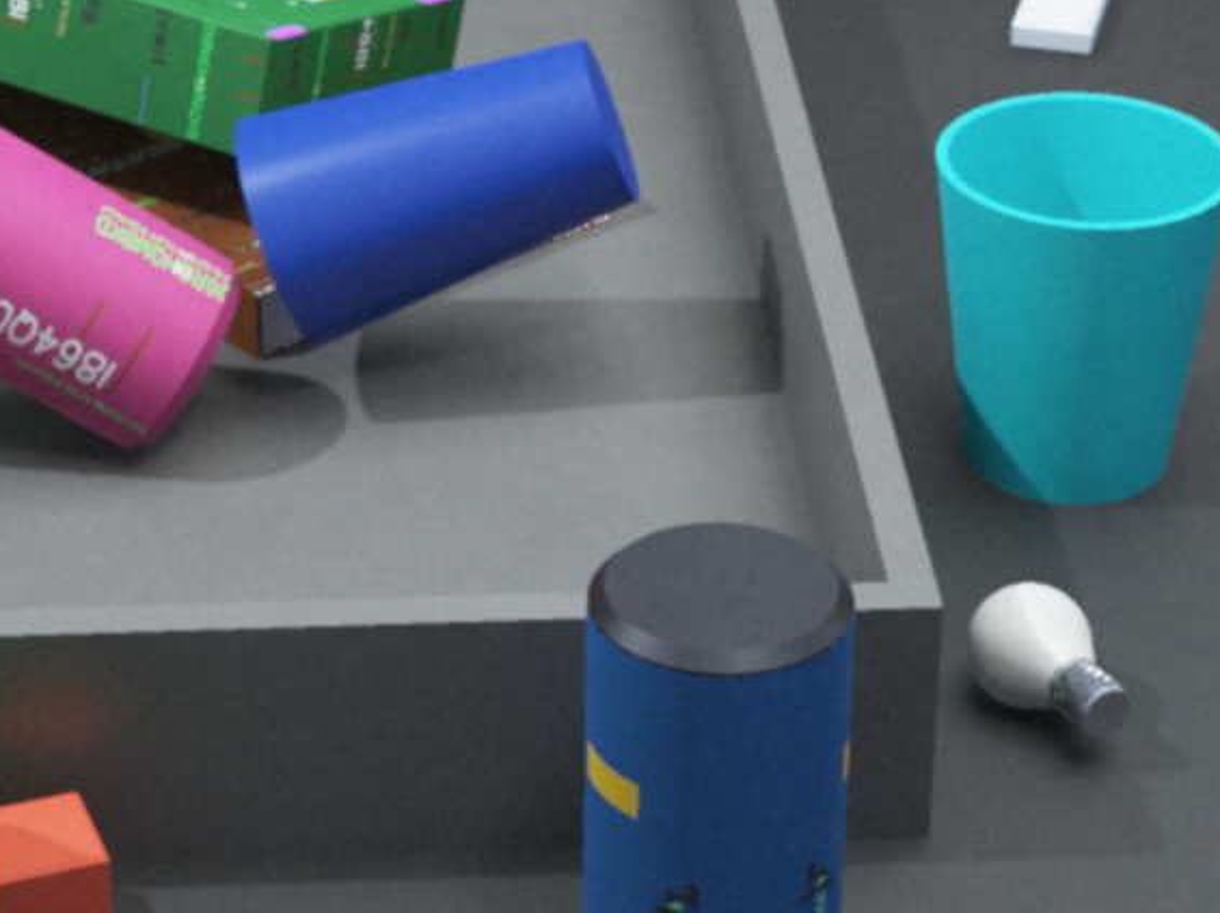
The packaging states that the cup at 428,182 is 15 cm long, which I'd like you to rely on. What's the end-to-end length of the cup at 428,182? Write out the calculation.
True size ~ 15.0 cm (your figure)
Answer: 15.0 cm
